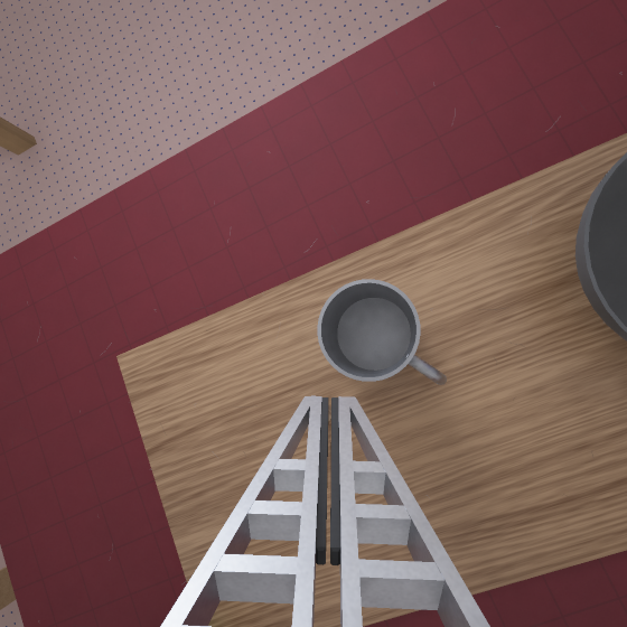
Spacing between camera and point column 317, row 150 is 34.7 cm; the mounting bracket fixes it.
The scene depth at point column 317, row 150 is 34.7 cm.
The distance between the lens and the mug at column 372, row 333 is 32 cm.
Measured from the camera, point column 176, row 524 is 34.2 cm away.
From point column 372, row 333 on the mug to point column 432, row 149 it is 15.7 cm.
